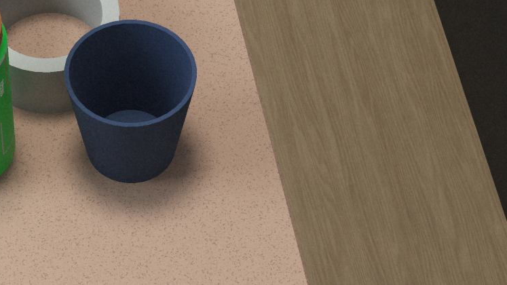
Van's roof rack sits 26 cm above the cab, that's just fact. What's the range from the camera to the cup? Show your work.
Real size ≈ 8.2 cm
Opposite edges: (76, 117), (195, 80)
Size in the image = √((195 − 76)² + (117 − 80)²) = 125 px
Focal length ≈ 2240 px
Depth = focal length × real size / size in the image = 2240 × 8.2 / 125 = 146.9 cm
